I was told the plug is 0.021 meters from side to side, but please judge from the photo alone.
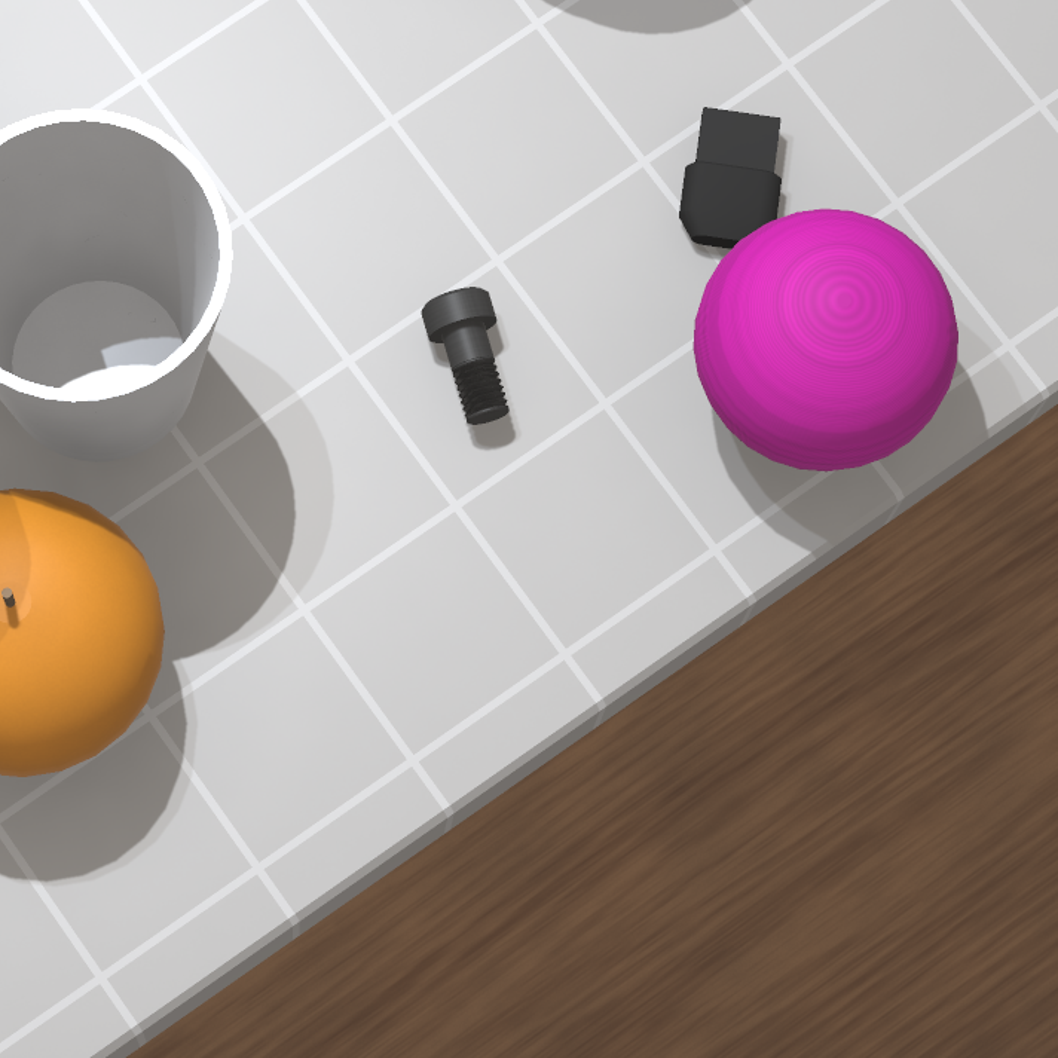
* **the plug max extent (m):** 0.037
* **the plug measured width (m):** 0.025
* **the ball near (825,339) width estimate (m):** 0.065
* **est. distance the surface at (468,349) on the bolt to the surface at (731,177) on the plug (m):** 0.086
